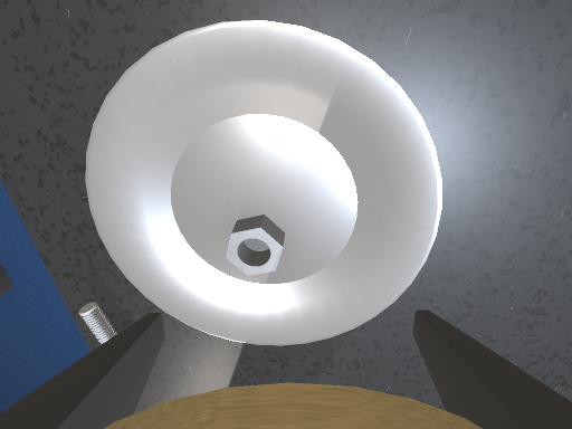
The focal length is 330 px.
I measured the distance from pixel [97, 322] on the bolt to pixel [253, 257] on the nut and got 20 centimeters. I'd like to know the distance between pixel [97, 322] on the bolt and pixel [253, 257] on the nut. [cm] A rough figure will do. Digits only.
20
